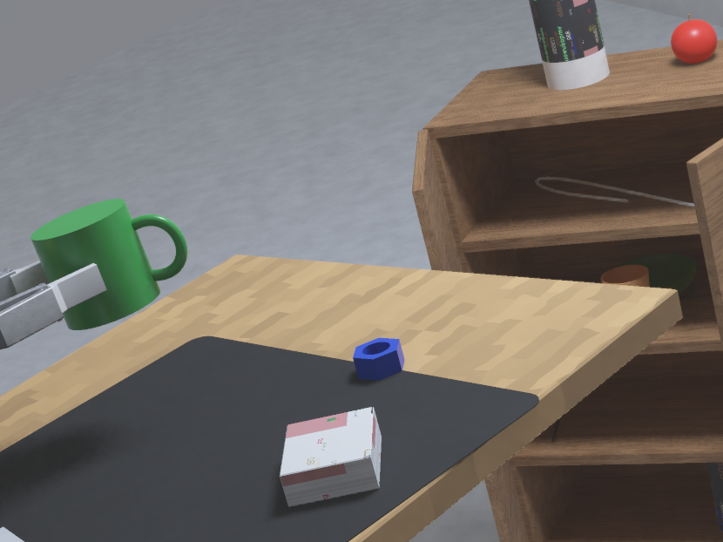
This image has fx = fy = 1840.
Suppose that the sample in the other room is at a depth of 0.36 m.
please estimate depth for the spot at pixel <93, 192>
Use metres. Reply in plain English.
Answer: The distance from the camera to the spot at pixel <93, 192> is 5.33 m.
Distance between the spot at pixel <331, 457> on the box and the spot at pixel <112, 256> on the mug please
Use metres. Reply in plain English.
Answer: Taking depth into account, the spot at pixel <331, 457> on the box and the spot at pixel <112, 256> on the mug are 0.27 m apart.
